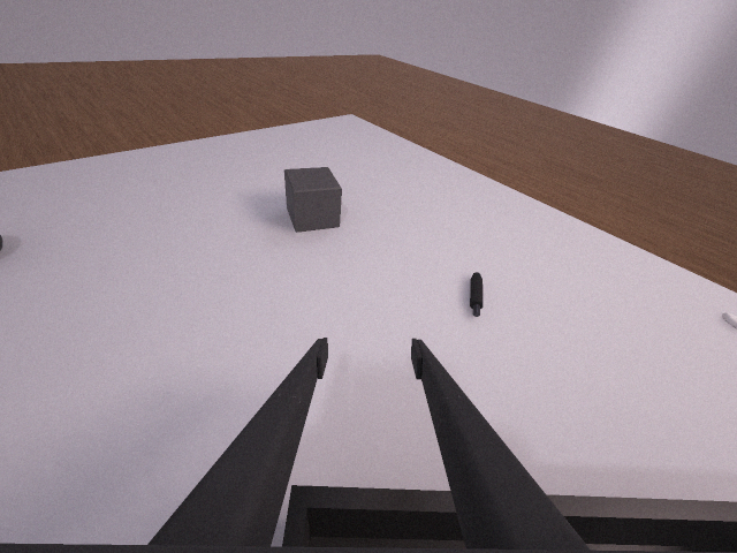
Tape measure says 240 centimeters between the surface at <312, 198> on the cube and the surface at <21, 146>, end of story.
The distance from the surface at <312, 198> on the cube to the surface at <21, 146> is 240 centimeters.
